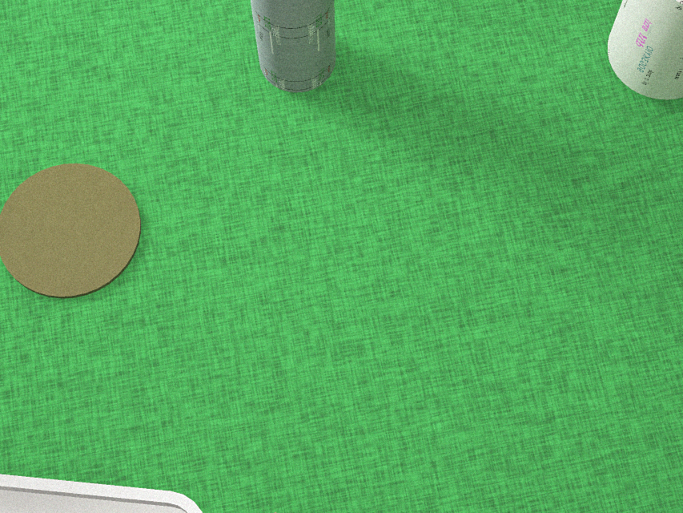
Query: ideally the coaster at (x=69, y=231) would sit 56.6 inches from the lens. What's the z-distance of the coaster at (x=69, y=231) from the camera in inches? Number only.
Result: 31.3
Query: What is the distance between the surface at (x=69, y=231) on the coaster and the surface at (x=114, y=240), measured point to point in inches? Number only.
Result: 1.2
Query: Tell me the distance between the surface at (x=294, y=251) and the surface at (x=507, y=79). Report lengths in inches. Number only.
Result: 7.6
